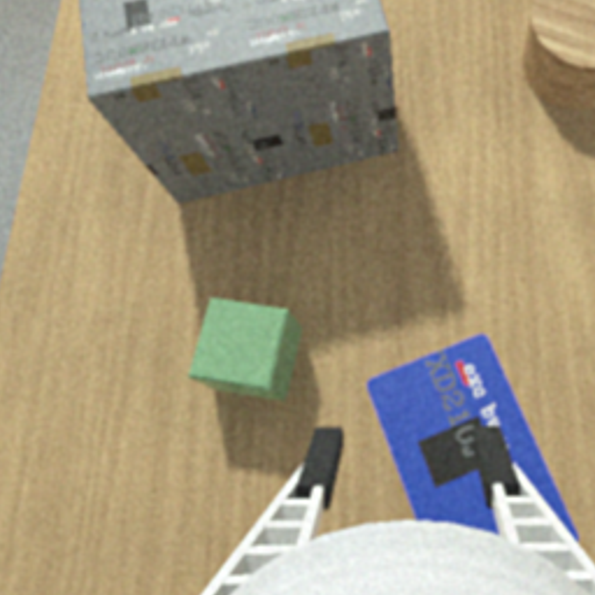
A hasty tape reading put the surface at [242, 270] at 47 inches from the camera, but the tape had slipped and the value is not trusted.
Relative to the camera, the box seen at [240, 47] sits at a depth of 8.2 inches.
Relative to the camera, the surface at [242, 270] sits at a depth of 10.8 inches.
